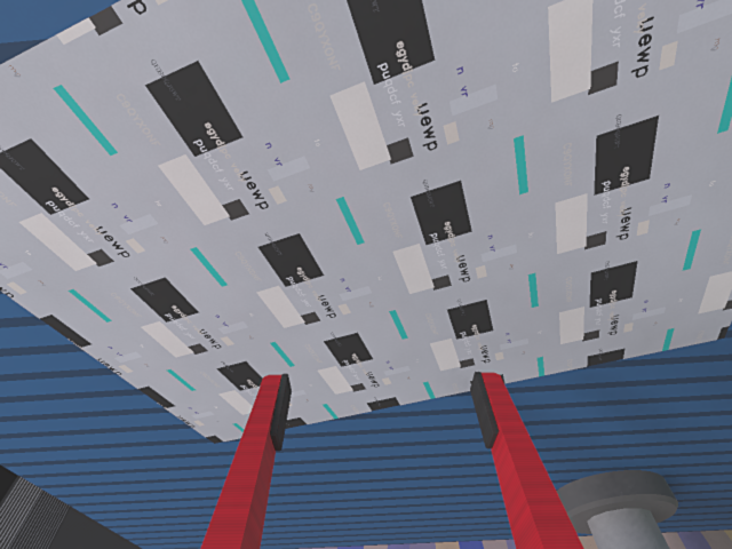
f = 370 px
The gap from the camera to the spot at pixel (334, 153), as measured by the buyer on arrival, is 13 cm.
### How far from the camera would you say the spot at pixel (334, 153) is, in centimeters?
13

